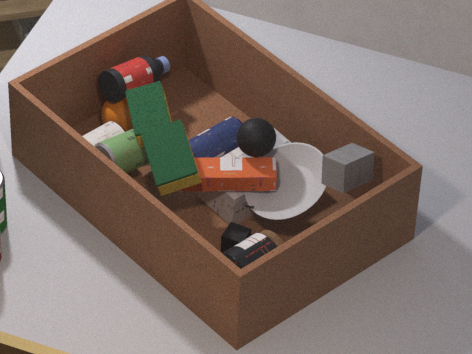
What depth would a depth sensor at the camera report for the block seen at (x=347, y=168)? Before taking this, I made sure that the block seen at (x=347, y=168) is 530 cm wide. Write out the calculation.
530 cm can't be right, so I'll go by the picture.
Physical span ≈ 8.7 cm
Opposite edges: (322, 166), (373, 169)
Span in the image = √((373 - 322)² + (169 - 166)²) = 51 px
Focal length ≈ 2180 px
Distance from the camera = focal length · physical span / span in the image = 2180 · 8.7 / 51 = 371.9 cm
